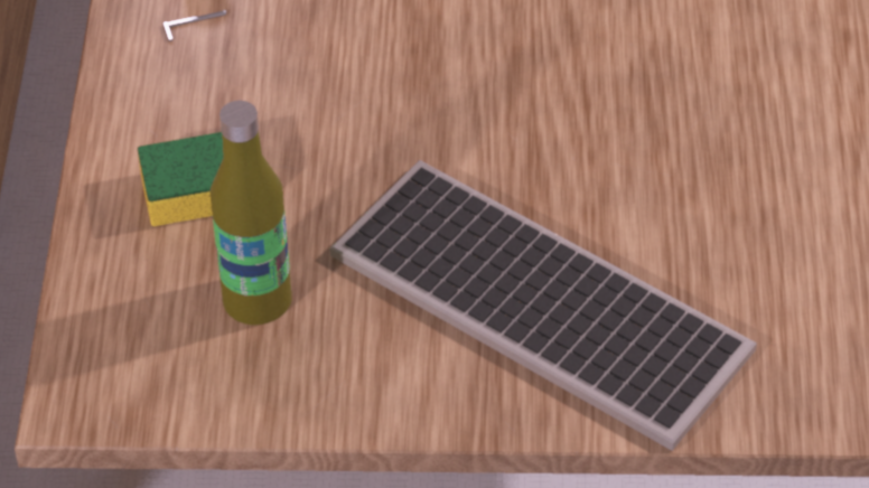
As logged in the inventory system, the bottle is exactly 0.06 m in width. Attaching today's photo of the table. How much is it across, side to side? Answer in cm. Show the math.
Actual size = 6.0 cm (your figure)
No estimate is needed, so the answer is 6.0 cm.
